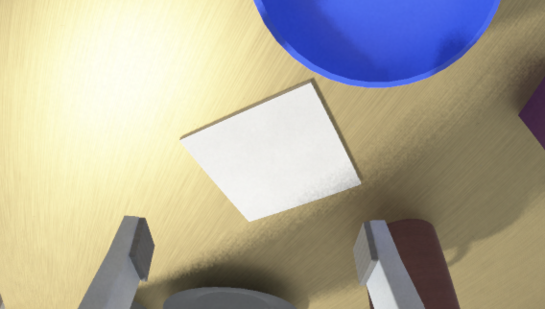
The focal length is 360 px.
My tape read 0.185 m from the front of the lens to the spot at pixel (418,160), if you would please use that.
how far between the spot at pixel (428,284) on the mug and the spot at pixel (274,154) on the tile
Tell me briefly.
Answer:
Straight line: 0.113 m.
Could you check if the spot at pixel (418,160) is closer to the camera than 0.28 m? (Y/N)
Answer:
Y.
